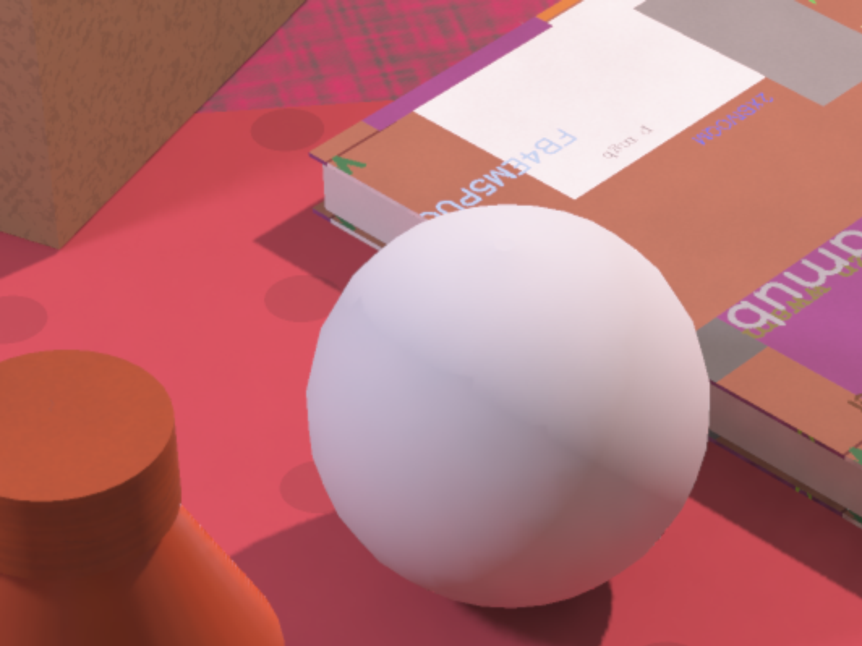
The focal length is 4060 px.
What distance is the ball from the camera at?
0.639 metres
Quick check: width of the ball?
0.065 metres
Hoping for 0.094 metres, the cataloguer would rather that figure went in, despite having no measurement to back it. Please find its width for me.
0.065 metres
